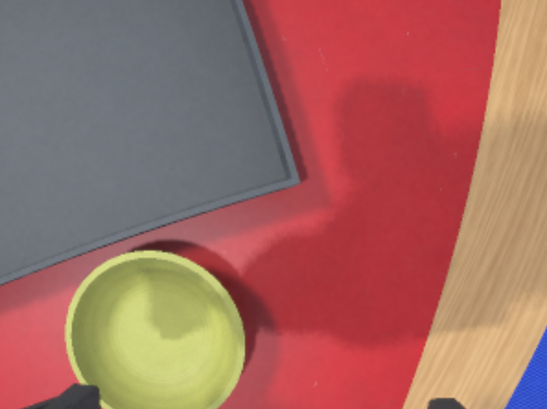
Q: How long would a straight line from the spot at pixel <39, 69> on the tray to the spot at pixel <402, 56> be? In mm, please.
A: 180 millimeters
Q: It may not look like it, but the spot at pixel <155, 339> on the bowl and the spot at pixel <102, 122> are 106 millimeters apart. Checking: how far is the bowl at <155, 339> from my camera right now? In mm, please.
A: 188 millimeters
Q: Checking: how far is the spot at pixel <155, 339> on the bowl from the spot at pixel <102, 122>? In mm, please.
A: 106 millimeters
